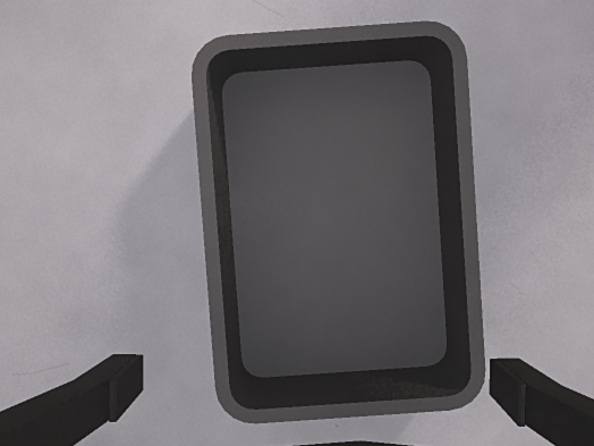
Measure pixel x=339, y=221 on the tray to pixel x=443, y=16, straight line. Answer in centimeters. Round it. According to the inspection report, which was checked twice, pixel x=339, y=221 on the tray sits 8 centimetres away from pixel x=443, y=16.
8
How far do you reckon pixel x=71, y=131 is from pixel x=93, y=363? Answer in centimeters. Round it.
8
